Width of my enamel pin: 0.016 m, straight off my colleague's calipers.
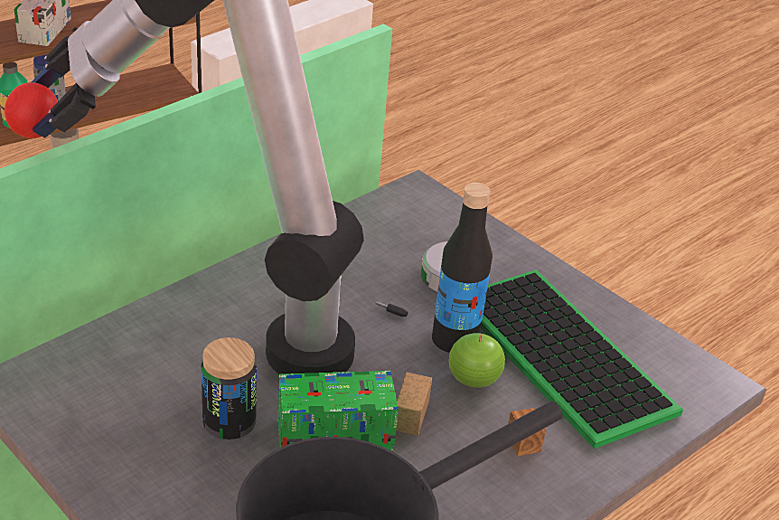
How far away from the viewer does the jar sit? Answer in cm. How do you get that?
Actual size: about 6.2 cm
Edge pixels: (201, 388), (256, 388)
Size in pixels = 256 - 201 = 55 px
Focal length: about 1200 px
Depth = focal length * actual size / size in pixels = 1200 * 6.2 / 55 = 135.3 cm
